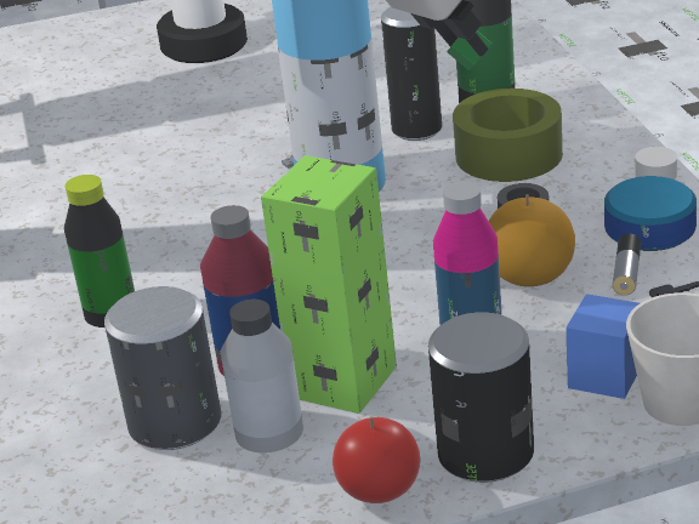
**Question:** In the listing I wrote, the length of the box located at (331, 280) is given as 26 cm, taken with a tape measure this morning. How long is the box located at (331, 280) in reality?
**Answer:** 26 cm.

